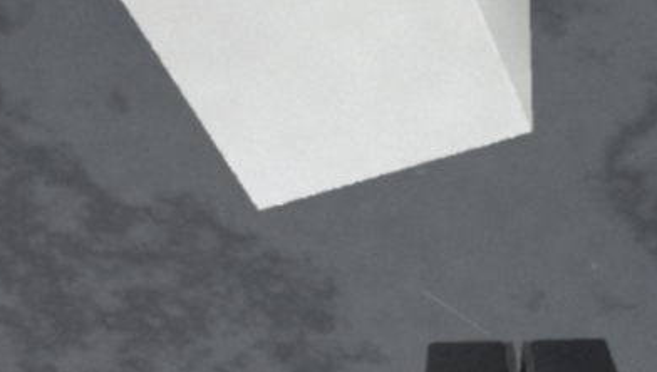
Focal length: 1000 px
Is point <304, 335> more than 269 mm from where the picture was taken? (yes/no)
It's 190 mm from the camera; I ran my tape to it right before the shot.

no

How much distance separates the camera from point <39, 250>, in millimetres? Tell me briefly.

That's 186 mm.

